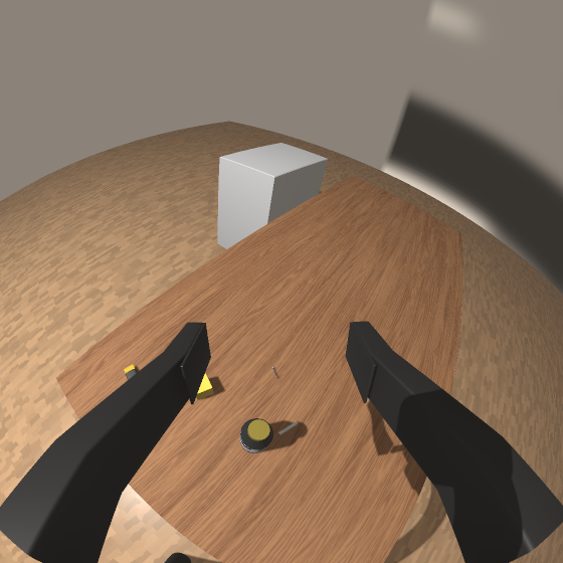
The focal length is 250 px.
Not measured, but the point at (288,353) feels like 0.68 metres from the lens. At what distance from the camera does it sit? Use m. Roughly 0.522 metres from the viewpoint.
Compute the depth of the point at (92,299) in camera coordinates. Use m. Looks like 1.259 metres.
